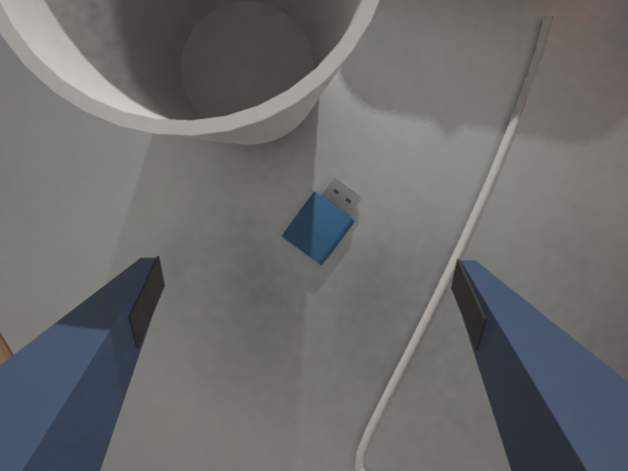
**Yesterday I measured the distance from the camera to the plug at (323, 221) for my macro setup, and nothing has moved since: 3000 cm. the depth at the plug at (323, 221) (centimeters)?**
Roughly 19.2 cm. The 3000 cm figure must have the wrong number or unit.

